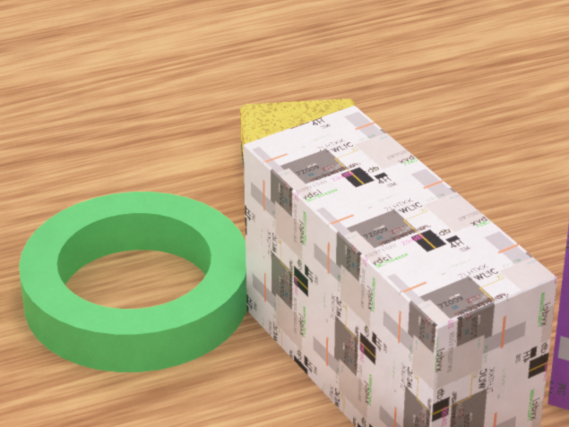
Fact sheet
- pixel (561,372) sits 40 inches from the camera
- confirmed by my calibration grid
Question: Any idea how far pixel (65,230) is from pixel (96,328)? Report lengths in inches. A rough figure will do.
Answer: 4 inches

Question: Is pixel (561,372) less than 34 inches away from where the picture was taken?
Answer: Nope.

